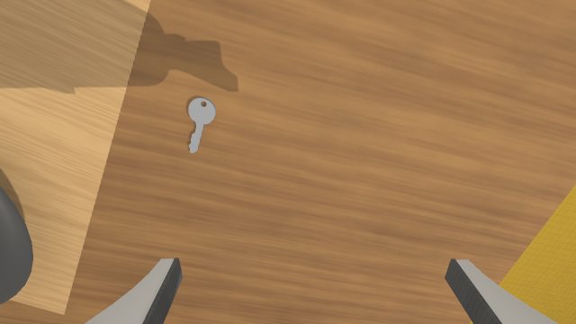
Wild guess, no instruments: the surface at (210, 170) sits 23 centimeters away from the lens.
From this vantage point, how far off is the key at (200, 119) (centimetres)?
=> 19.3
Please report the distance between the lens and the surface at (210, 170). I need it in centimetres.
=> 21.2
